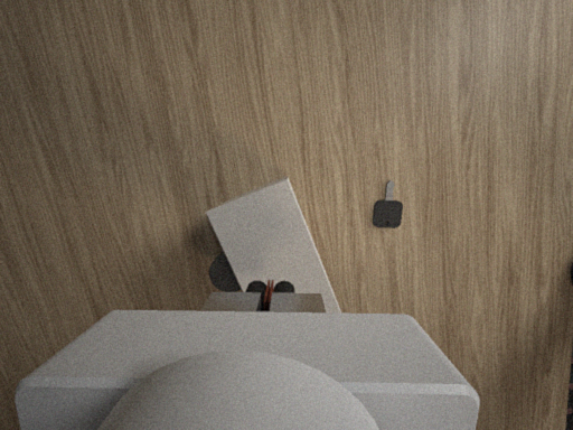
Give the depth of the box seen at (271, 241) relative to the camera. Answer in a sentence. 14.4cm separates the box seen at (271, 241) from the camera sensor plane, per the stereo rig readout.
It's 14.4cm away.
